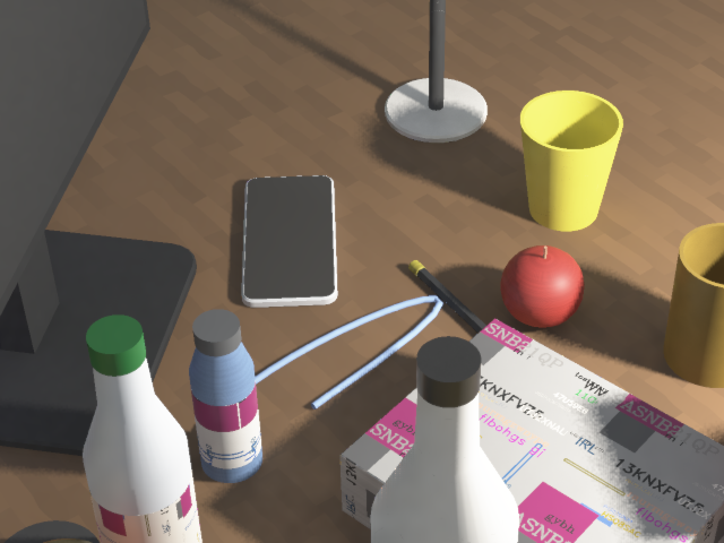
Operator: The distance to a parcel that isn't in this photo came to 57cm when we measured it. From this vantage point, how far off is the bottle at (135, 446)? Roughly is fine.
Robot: 85cm
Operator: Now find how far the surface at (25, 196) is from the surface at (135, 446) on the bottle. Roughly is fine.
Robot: 27cm
